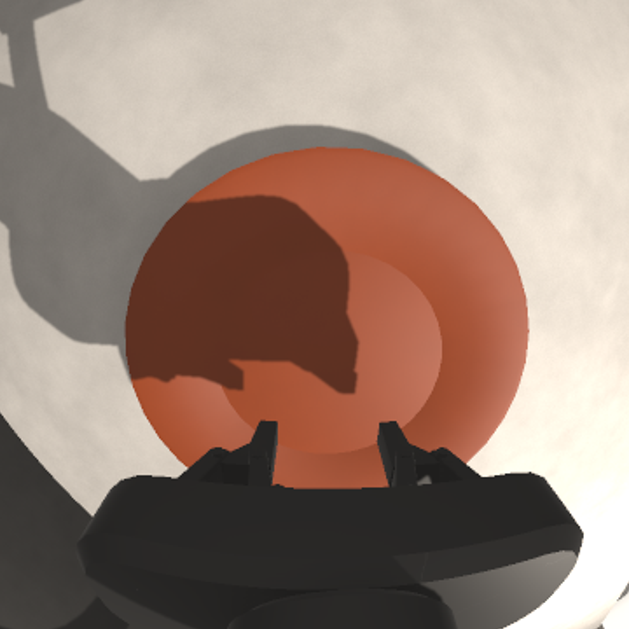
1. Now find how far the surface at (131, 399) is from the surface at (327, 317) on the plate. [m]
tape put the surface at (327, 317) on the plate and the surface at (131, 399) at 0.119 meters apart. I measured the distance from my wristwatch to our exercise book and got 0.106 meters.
0.119 meters
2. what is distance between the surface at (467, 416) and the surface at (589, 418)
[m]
around 0.116 meters
